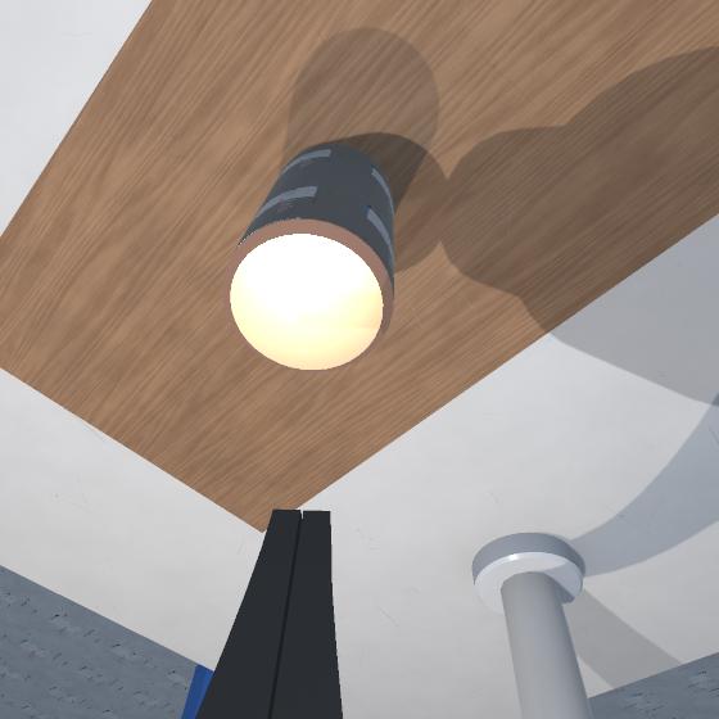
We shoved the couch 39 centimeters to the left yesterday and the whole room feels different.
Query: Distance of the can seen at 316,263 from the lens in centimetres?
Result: 19.9
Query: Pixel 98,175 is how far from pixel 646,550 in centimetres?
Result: 49.3
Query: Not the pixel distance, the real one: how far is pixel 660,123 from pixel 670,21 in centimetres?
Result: 4.5
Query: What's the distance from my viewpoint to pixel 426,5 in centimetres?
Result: 25.6
